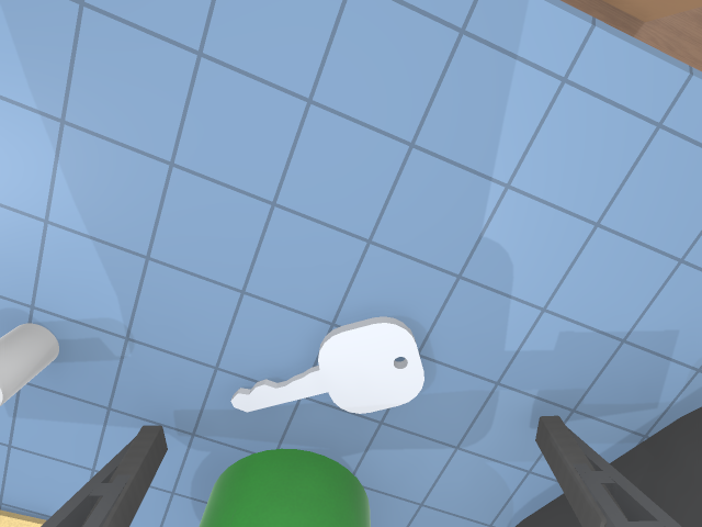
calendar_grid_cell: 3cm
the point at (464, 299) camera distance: 11.6cm
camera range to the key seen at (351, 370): 12cm
